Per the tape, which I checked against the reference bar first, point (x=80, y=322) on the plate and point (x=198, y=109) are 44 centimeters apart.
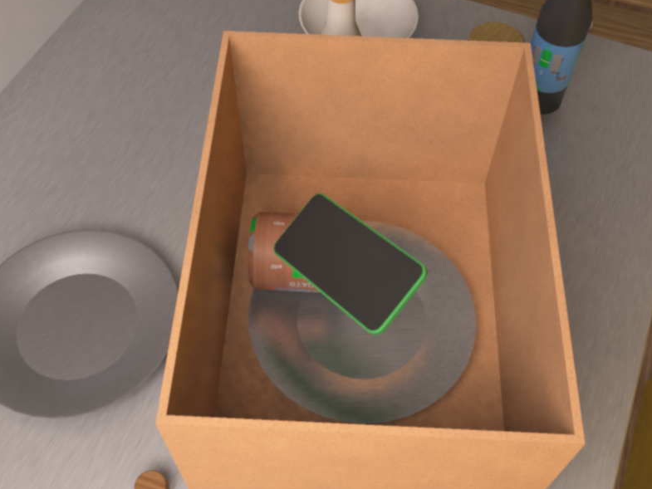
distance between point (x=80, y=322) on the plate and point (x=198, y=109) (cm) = 44
